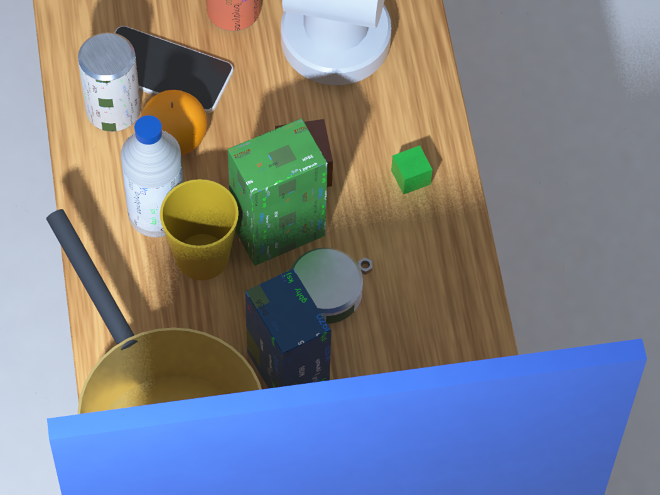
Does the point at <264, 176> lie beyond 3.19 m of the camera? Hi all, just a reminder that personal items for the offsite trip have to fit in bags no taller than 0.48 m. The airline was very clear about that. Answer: No
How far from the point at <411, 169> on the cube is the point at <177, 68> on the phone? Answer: Approx. 0.32 m
